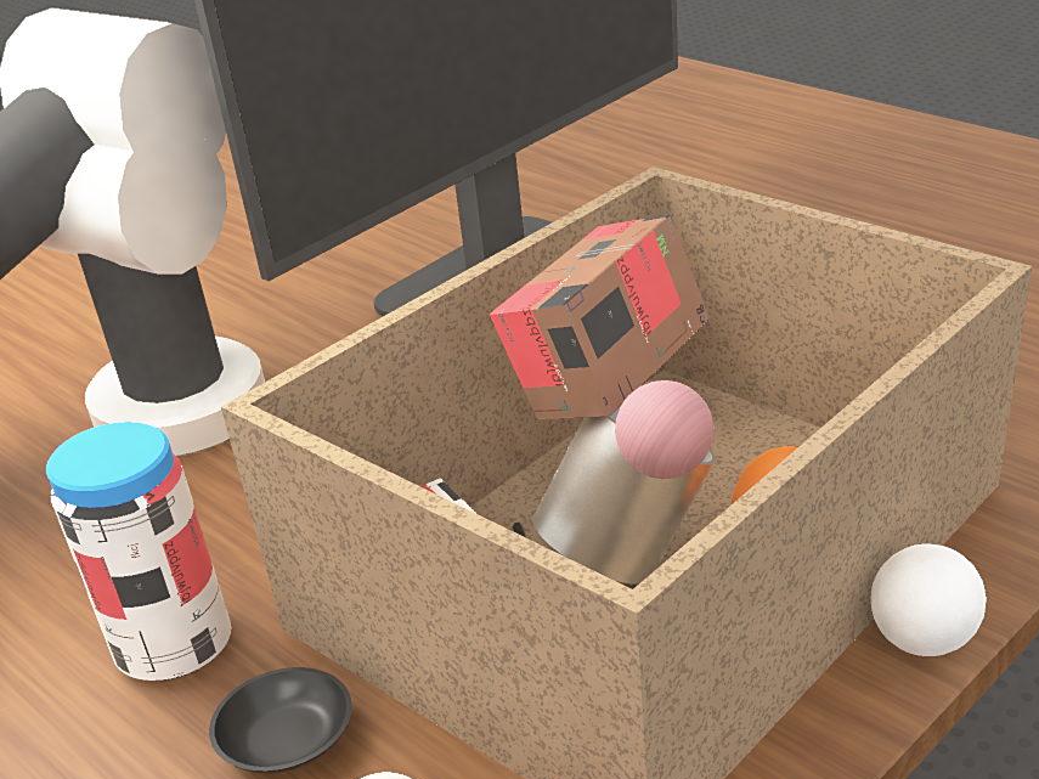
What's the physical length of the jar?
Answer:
Around 159 mm long.
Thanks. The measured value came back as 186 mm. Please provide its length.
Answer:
186 mm.
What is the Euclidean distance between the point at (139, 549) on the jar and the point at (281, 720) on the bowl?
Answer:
Straight line: 150 mm.
